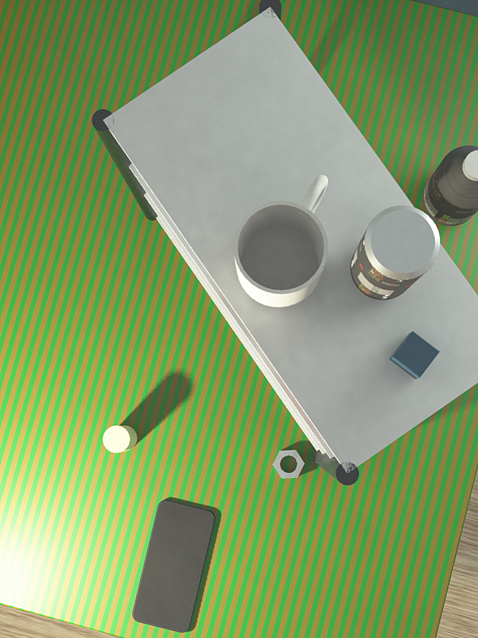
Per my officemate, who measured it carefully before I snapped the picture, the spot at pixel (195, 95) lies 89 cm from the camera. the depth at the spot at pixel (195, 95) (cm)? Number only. 89
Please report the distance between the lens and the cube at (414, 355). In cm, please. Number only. 83.9
